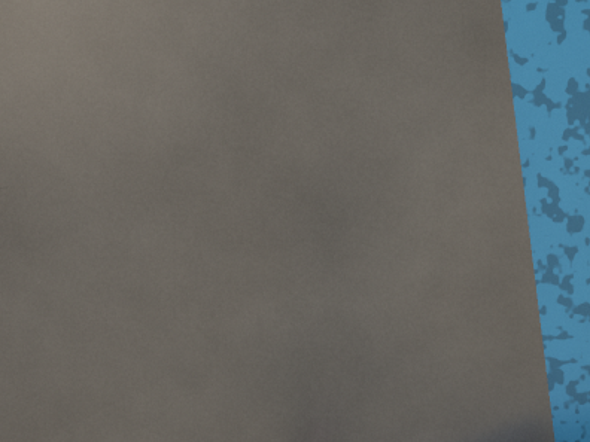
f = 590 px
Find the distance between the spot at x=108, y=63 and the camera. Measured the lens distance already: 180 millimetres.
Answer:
I'll go with the given 180 millimetres.
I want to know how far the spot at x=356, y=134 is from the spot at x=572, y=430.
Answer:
111 millimetres
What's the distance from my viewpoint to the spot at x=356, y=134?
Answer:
175 millimetres.
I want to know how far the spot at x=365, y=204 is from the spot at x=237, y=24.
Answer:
65 millimetres
